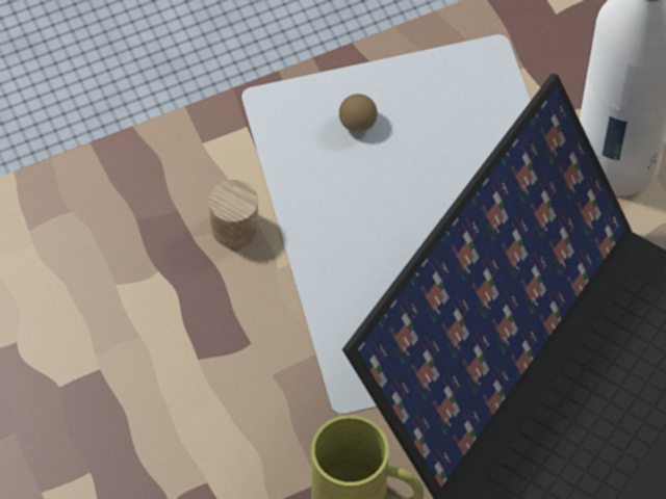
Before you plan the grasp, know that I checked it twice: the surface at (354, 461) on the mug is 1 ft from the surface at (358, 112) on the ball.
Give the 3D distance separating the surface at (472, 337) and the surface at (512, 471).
About 0.4 ft
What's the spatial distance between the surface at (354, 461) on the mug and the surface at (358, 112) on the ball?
1 ft
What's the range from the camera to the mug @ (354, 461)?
About 6 ft
